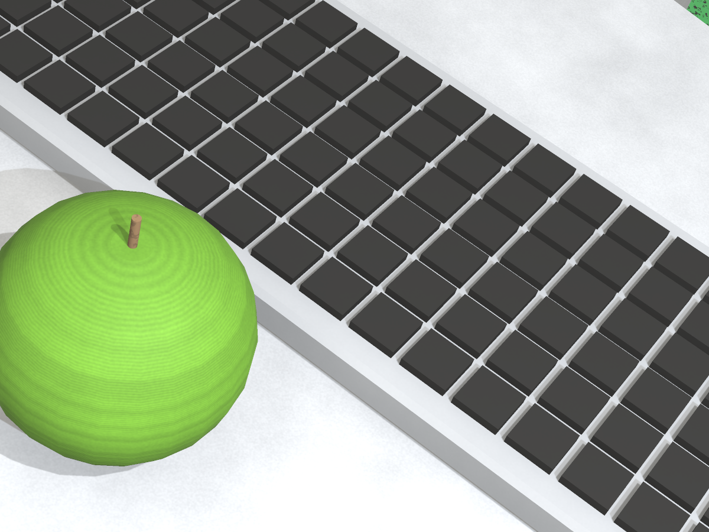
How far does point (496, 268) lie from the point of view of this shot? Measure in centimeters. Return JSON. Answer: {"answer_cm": 45.2}
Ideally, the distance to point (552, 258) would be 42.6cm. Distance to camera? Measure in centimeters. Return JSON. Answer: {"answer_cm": 46}
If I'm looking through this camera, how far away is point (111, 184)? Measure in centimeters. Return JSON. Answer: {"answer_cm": 44.5}
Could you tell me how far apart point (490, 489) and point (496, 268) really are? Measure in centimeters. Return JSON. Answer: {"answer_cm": 7.5}
